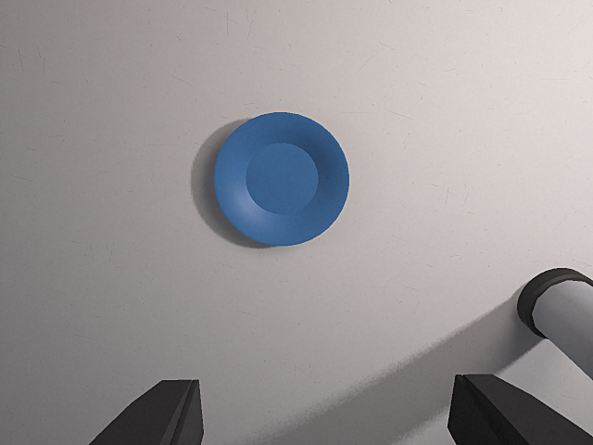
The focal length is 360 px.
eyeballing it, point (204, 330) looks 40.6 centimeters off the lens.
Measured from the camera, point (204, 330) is 44.7 centimeters away.
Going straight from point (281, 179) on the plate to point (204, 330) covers 21.6 centimeters.
